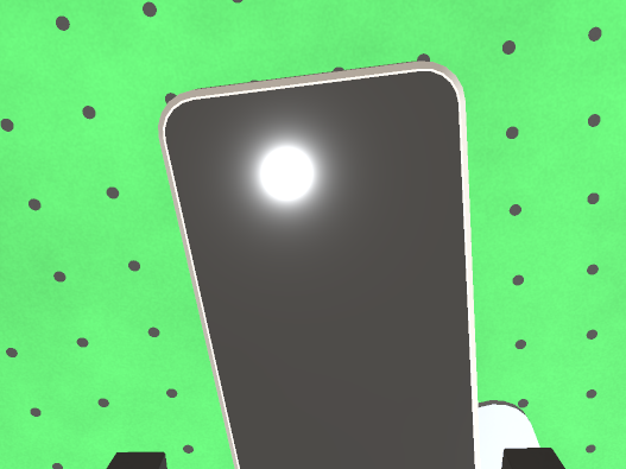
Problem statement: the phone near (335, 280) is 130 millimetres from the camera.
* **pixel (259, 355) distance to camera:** 138 millimetres
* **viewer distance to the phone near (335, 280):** 130 millimetres
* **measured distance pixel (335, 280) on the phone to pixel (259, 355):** 30 millimetres
